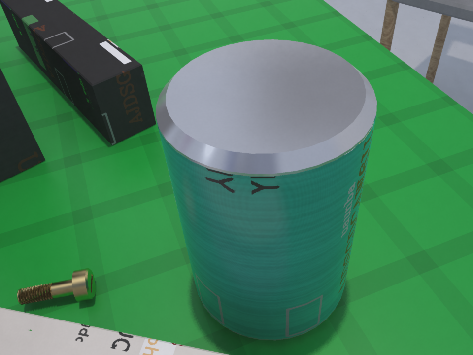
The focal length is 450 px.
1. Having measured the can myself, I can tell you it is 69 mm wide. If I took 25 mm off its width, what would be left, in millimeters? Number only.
44
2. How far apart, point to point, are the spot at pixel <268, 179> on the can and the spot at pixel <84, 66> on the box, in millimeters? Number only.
206
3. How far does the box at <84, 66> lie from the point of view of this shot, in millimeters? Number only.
291
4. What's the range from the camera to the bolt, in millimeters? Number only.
217
